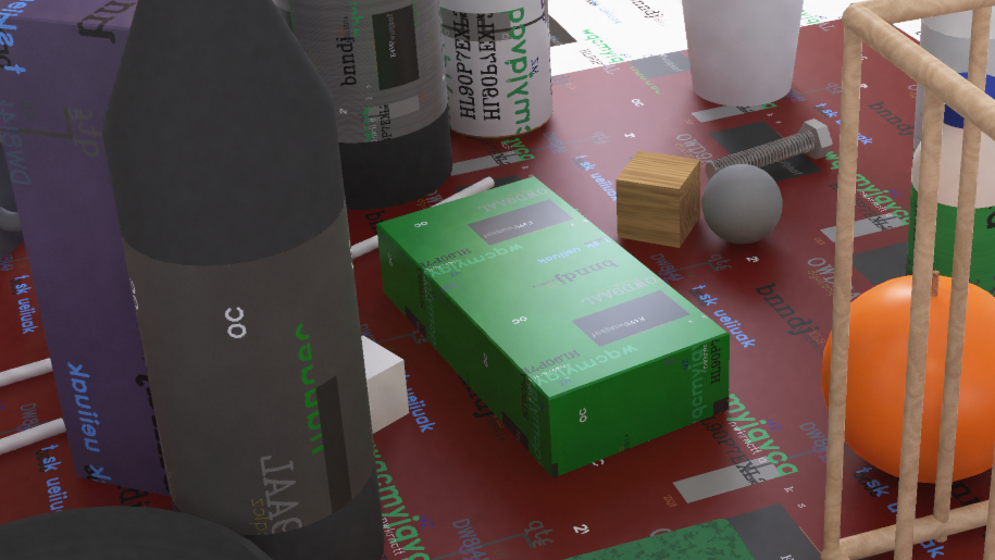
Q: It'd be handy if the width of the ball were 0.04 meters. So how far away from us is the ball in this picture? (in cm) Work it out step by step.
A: Real size ~ 3.9 cm
Edge pixels: (701, 204), (781, 204)
Size in the image = 781 - 701 = 80 px
Focal length ~ 1610 px
Distance = focal length * real size / size in the image = 1610 * 3.9 / 80 = 78.5 cm
